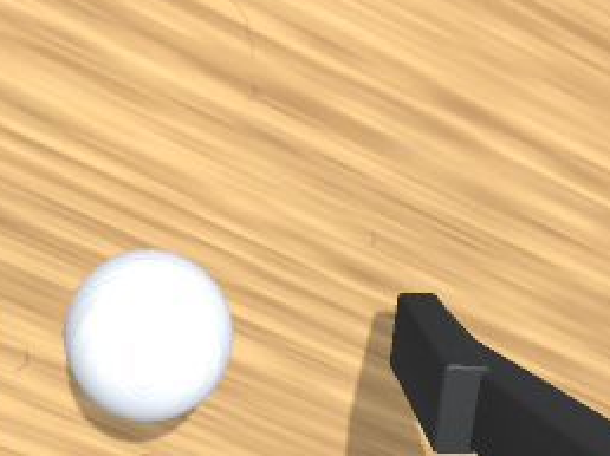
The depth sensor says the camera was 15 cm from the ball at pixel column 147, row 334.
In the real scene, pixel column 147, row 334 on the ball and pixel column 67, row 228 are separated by 5 cm, point to point.
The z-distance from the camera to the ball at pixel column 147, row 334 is 15 cm.
